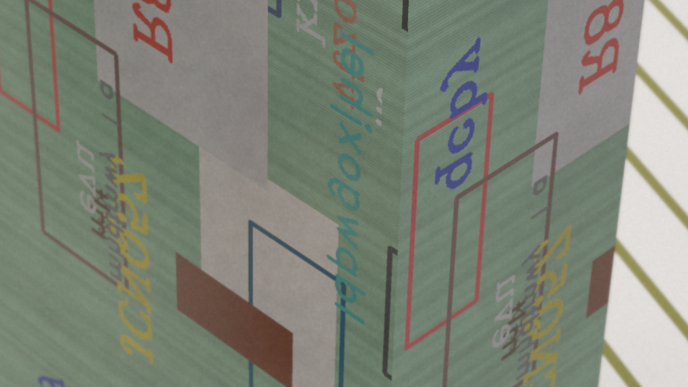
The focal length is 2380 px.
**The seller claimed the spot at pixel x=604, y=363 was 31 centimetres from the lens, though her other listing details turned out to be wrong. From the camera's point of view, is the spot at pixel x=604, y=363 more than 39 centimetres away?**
yes

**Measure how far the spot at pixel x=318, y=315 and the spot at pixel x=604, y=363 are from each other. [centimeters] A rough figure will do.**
about 17 centimetres

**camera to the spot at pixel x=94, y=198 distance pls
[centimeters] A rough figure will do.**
about 44 centimetres

